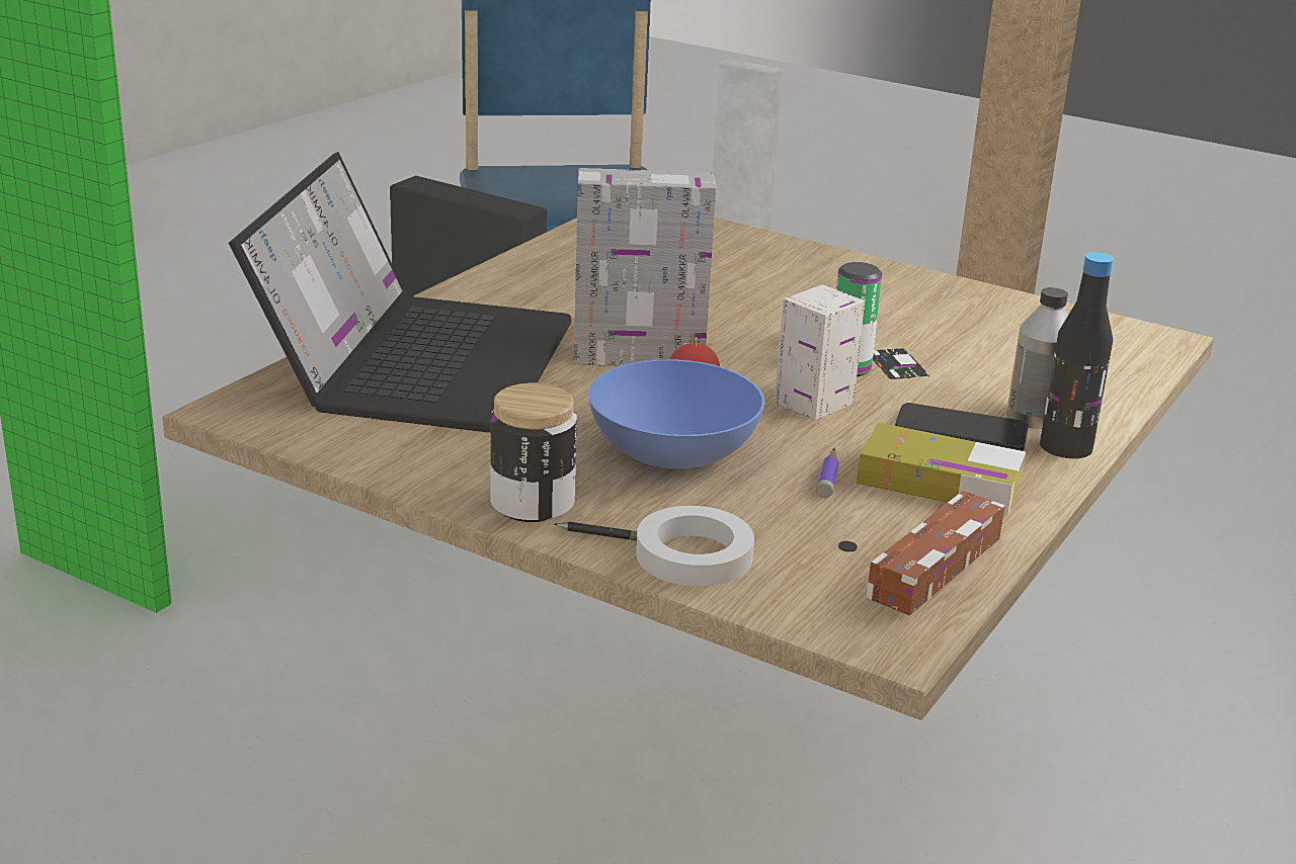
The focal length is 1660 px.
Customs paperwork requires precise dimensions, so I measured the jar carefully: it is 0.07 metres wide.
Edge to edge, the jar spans 0.07 metres.
